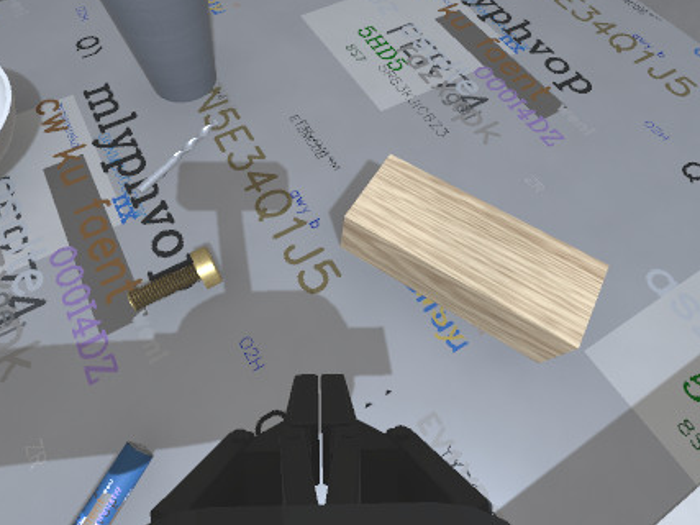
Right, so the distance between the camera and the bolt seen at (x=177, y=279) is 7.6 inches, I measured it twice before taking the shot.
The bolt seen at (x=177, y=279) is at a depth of 7.6 inches.
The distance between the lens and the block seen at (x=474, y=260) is 7.5 inches.
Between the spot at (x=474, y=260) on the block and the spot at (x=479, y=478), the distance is 3.7 inches.
